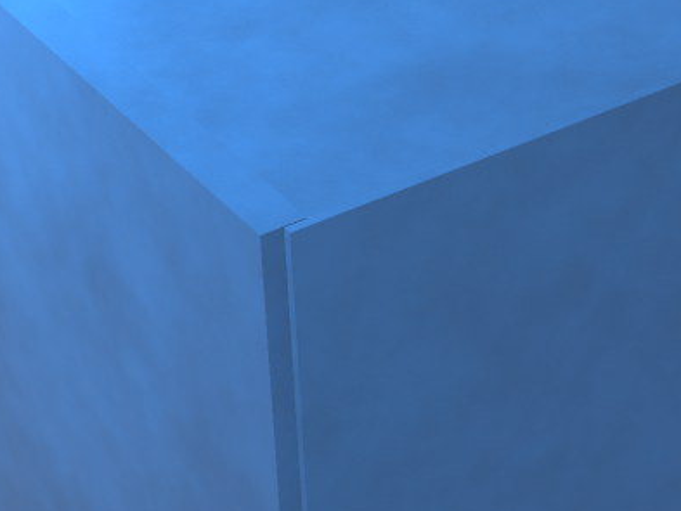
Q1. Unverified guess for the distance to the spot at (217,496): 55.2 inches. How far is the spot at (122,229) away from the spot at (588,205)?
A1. approx 6.2 inches

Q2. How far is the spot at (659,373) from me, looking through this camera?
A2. Depth: 36.3 inches.

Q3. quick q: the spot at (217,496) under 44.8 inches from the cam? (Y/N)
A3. Y

